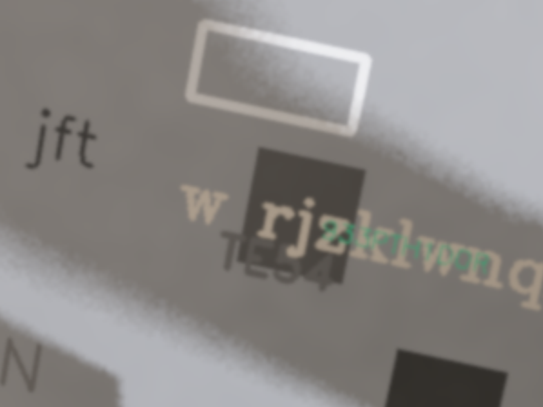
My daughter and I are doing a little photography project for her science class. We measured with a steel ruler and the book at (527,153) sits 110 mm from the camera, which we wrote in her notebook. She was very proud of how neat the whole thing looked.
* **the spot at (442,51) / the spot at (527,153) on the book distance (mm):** 14
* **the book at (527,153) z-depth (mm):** 110
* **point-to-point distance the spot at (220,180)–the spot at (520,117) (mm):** 33
